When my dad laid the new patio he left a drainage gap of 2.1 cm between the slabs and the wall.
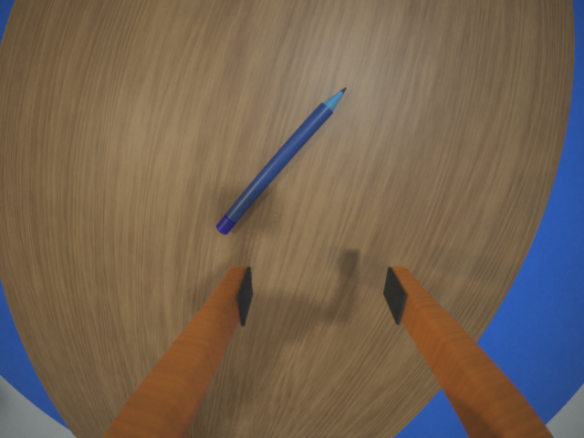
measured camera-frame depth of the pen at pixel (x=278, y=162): 17.2 cm
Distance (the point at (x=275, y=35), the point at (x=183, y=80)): 7.2 cm
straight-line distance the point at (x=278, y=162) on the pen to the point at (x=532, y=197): 22.8 cm
